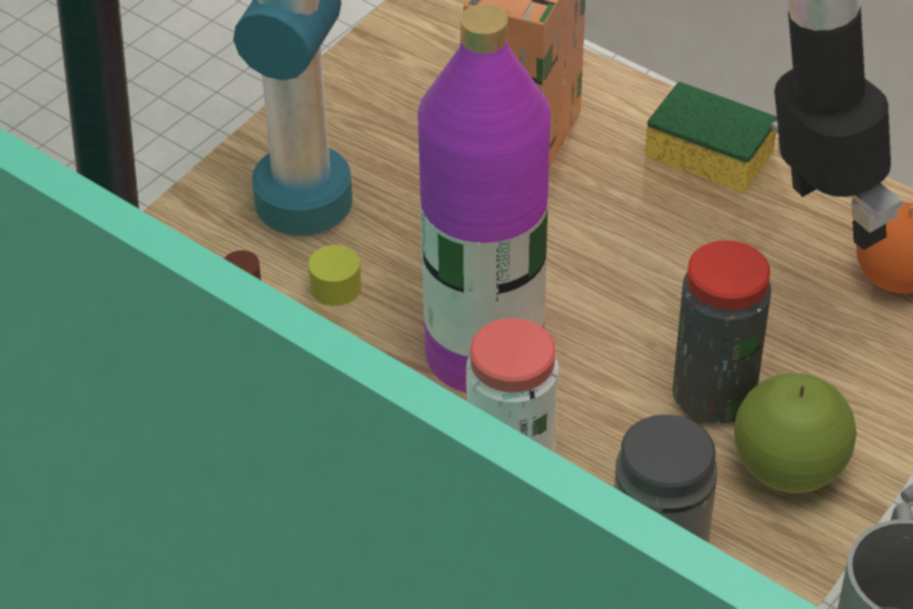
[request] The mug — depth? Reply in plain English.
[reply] The mug sits 1.34 m from the camera.
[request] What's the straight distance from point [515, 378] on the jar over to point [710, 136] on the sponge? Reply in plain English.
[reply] The segment joining point [515, 378] on the jar and point [710, 136] on the sponge has a length of 0.36 m.
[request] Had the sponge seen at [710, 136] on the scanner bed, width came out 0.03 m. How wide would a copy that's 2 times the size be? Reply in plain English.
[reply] That comes to 0.06 m.
